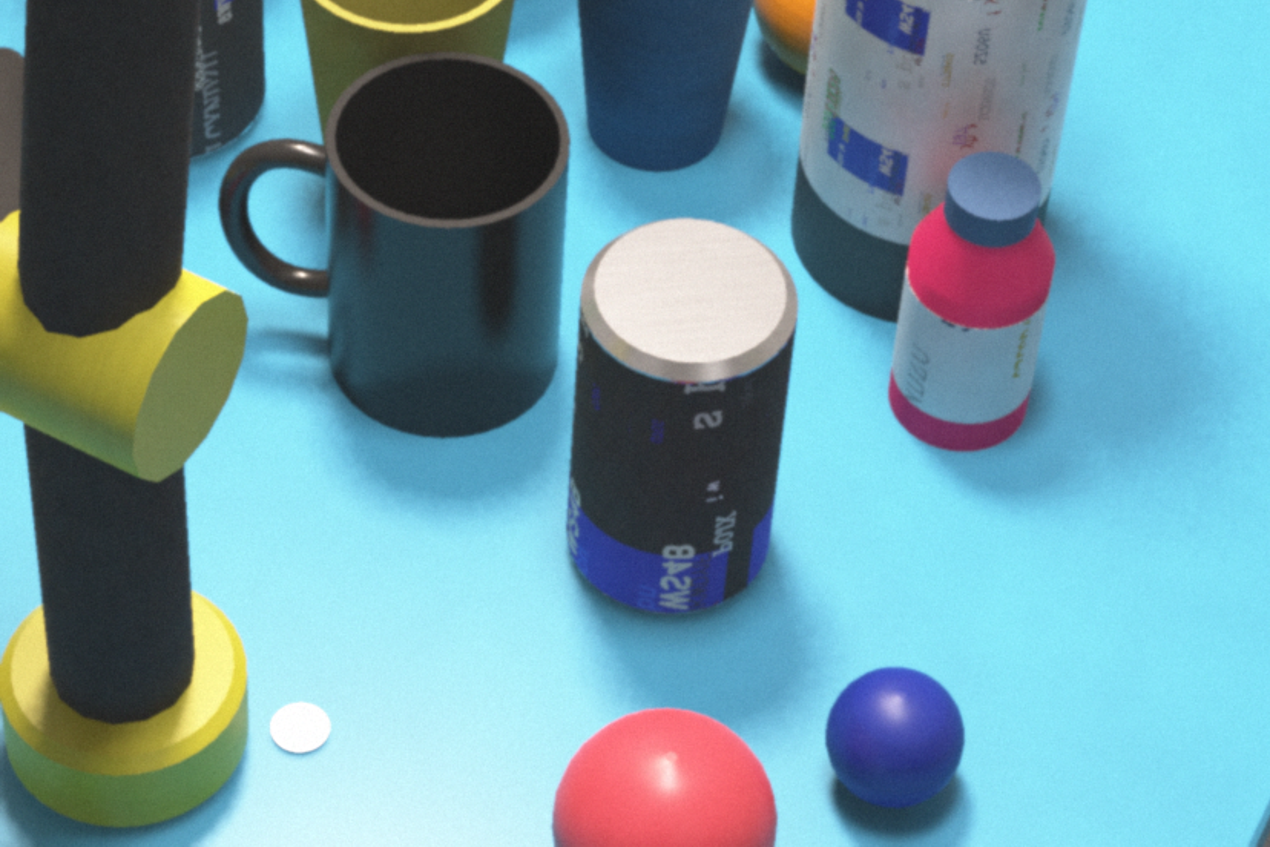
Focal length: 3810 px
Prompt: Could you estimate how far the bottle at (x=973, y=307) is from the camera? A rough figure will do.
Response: 122 centimetres.

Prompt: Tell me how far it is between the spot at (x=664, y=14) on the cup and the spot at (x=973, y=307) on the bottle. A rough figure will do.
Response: 15 centimetres.

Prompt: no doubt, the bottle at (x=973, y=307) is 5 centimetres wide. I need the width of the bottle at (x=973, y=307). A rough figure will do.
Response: 5 centimetres.

